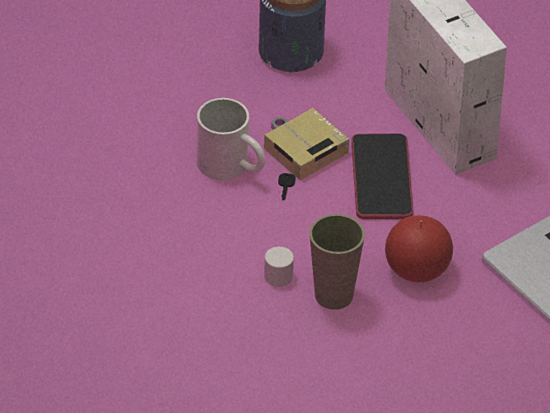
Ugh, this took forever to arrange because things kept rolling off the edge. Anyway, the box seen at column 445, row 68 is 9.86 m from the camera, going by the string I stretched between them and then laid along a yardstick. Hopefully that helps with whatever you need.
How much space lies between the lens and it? 9.86 m
